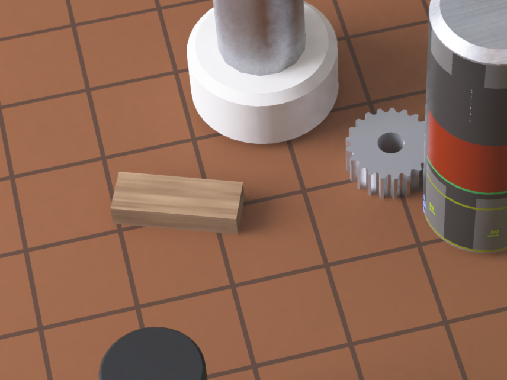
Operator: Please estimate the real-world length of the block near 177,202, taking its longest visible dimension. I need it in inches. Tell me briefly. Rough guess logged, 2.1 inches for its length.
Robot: 2.2 inches or so.
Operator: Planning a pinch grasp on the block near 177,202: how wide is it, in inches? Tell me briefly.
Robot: Looks like 0.9 inches.
